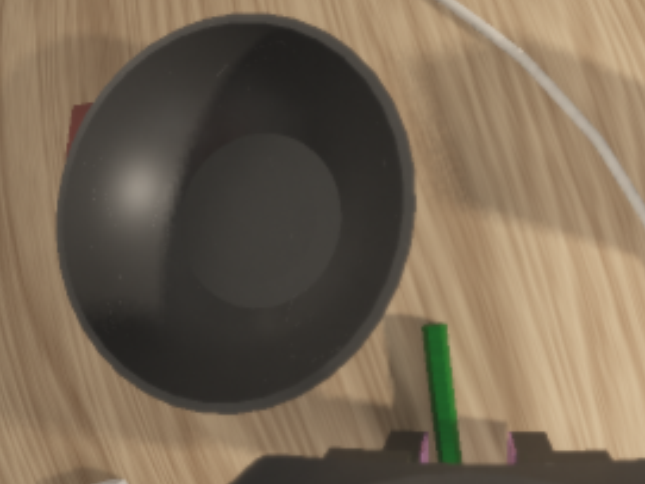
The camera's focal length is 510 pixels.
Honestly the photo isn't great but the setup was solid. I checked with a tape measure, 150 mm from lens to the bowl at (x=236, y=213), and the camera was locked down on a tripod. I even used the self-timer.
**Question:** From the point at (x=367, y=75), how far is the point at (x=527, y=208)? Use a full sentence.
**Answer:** The point at (x=367, y=75) and the point at (x=527, y=208) are 60 mm apart.

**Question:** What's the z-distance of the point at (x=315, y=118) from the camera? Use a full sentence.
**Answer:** The distance from the camera to the point at (x=315, y=118) is 140 mm.

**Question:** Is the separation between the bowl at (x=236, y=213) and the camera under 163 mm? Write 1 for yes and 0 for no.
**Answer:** 1

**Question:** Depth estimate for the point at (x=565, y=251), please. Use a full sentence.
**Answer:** The point at (x=565, y=251) sits 131 mm from the camera.

